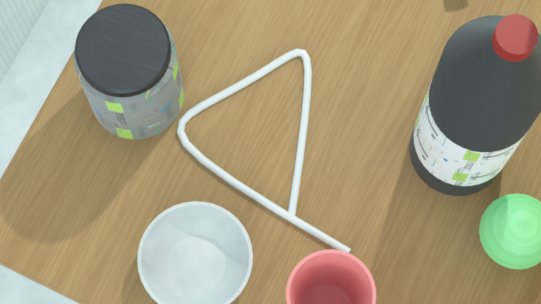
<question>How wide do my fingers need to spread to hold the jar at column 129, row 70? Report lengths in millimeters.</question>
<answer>Around 83 millimeters.</answer>
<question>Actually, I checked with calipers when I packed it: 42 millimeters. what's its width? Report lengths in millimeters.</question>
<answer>42 millimeters.</answer>
